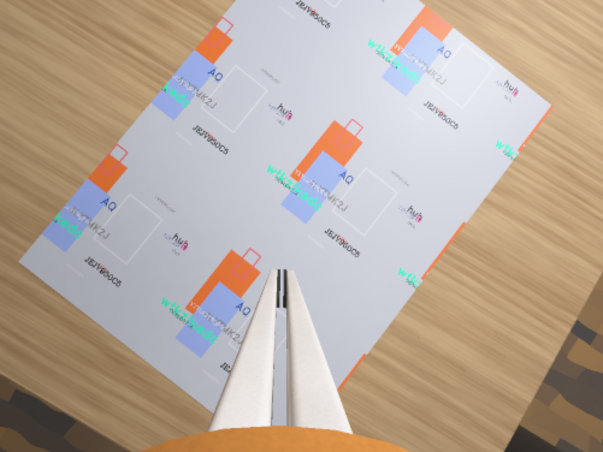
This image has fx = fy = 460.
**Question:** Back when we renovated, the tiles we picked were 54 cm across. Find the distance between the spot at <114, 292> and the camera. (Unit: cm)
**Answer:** Close to 28 cm.

